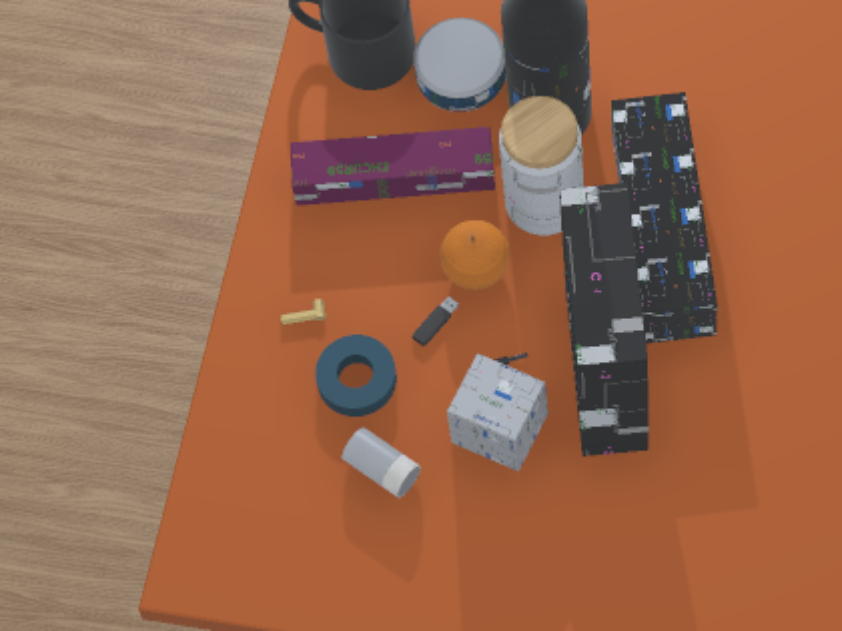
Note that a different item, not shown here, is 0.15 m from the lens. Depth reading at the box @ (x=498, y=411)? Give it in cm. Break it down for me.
Actual size ≈ 7.8 cm
Edge pixels: (457, 391), (537, 431)
Size in the image = √((537 − 457)² + (431 − 391)²) = 89 px
Focal length ≈ 3120 px
Depth = focal length × actual size ÷ size in the image = 3120 × 7.8 ÷ 89 = 273.4 cm
